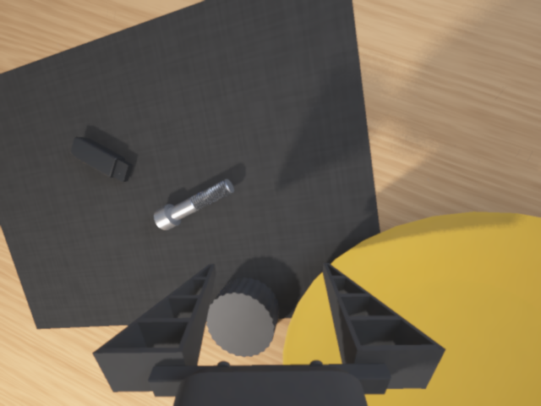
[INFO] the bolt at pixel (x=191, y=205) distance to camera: 0.192 m
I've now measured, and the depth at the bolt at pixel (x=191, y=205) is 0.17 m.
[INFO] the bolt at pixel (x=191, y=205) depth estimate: 0.17 m
